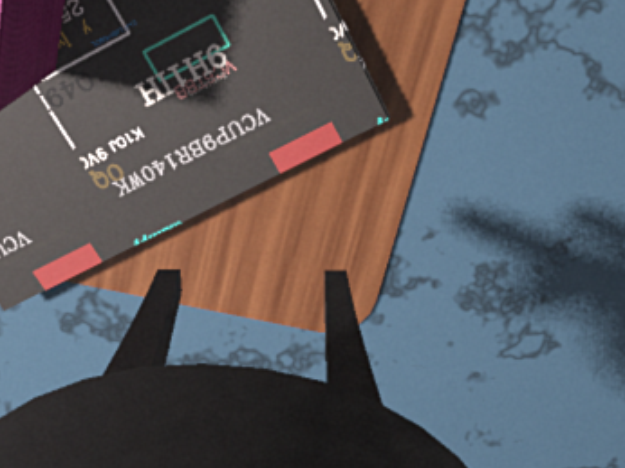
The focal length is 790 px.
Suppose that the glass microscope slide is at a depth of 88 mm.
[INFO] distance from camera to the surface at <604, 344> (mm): 247
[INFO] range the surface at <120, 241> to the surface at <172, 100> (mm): 43
